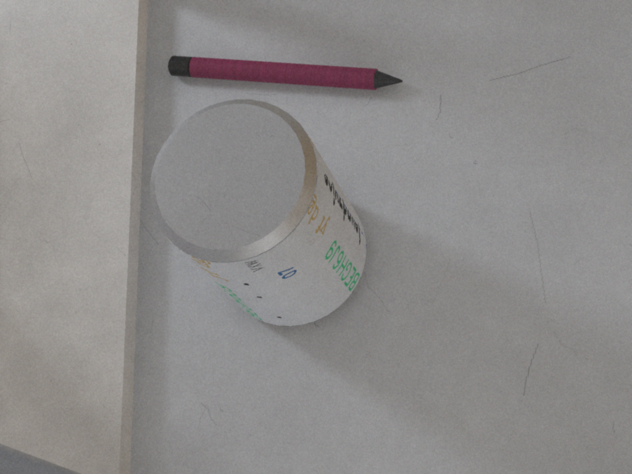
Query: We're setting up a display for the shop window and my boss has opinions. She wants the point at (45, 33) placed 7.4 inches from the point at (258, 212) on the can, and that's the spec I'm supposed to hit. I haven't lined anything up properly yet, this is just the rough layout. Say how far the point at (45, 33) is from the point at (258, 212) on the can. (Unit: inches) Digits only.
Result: 9.4
